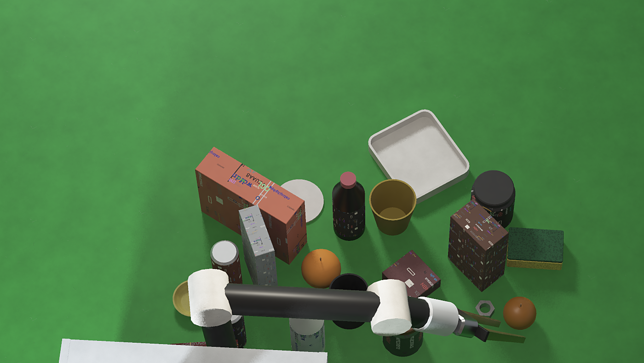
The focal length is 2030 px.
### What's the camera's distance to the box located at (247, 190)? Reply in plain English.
Maybe 3.83 metres.

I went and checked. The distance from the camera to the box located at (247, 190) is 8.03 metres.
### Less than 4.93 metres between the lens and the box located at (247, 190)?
no

